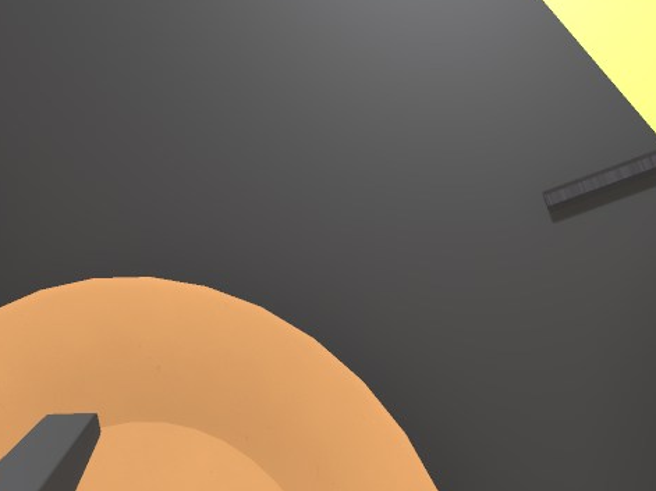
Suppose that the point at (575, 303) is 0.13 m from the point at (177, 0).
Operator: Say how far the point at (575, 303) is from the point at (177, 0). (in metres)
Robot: I'll go with the given 0.13 m.
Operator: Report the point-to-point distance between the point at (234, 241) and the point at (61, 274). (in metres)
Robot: It comes to 0.05 m.
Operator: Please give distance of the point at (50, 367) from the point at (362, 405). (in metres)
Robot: 0.082 m
